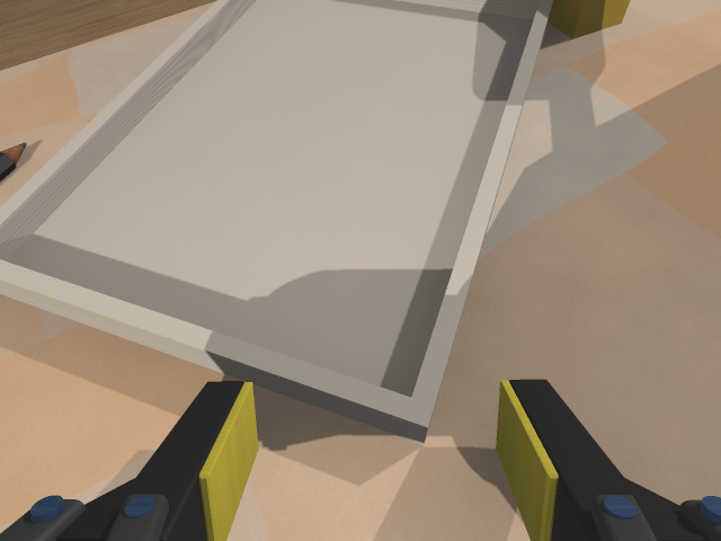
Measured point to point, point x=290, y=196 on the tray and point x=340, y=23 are 119mm apart.
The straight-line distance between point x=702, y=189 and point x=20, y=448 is 230mm.
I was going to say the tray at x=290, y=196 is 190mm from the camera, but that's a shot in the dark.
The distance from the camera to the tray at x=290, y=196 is 179mm.
